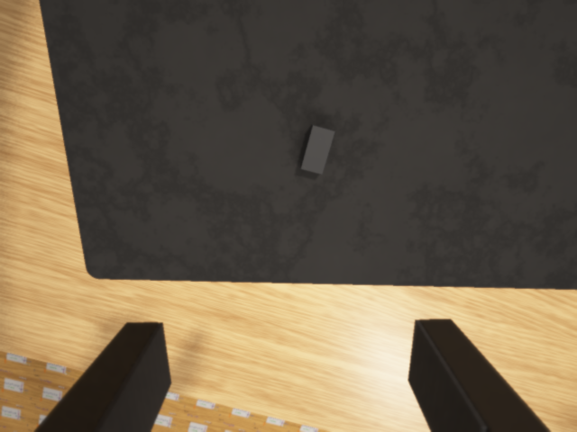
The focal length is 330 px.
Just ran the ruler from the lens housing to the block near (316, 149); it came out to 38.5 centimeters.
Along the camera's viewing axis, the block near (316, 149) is 38.5 centimeters out.
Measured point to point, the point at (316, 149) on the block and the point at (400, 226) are 15.2 centimeters apart.
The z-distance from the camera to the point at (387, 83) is 38 centimeters.
